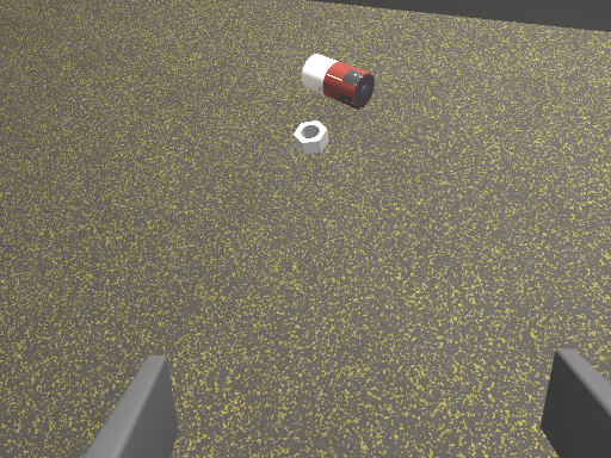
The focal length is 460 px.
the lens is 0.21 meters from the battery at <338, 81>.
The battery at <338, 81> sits 0.21 meters from the camera.
